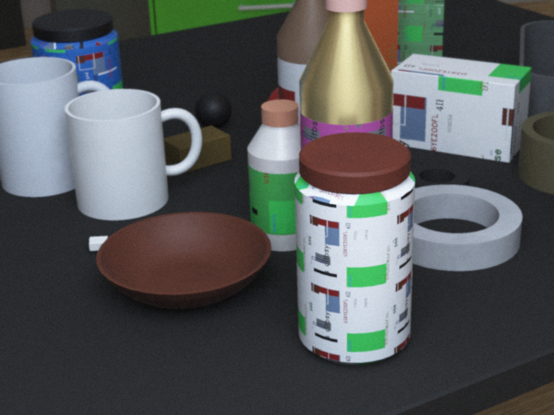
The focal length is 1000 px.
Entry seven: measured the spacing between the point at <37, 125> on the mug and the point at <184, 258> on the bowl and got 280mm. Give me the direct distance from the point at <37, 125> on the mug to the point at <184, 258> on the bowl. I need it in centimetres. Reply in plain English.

It comes to 28 centimeters.

